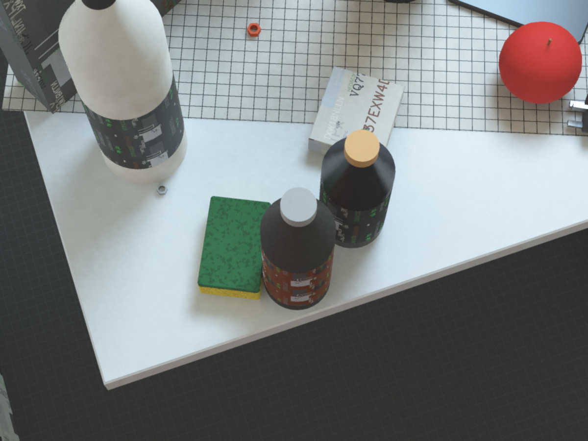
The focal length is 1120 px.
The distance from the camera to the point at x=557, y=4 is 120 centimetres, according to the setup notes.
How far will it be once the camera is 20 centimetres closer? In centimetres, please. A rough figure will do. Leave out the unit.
100

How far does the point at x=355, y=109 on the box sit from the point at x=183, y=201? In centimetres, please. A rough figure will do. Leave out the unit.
20

